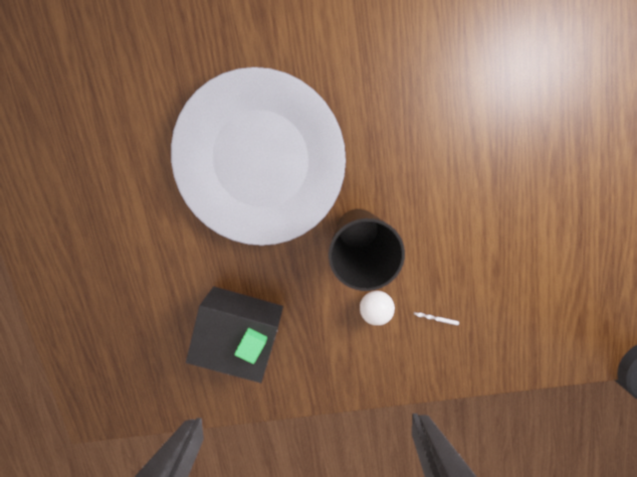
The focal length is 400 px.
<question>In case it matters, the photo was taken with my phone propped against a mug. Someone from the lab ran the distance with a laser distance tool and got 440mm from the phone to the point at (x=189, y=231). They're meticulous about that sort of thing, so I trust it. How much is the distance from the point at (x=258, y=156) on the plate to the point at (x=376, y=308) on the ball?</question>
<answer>About 204mm</answer>
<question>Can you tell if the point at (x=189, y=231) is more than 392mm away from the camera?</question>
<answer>Yes</answer>
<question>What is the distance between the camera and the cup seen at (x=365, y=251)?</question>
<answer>About 423mm</answer>
